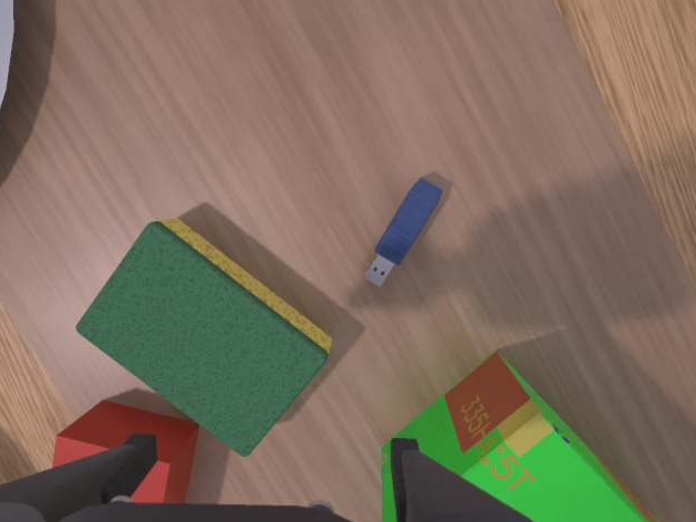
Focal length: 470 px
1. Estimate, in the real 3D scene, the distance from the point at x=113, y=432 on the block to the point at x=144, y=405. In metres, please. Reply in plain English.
The point at x=113, y=432 on the block and the point at x=144, y=405 are 0.023 metres apart.
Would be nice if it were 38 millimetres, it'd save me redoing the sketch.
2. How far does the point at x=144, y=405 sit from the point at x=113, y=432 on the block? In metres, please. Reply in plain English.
Measured in 3D, the distance from the point at x=113, y=432 on the block to the point at x=144, y=405 is 0.023 metres.
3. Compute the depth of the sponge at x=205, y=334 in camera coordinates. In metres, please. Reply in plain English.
Along the camera's viewing axis, the sponge at x=205, y=334 is 0.193 metres out.
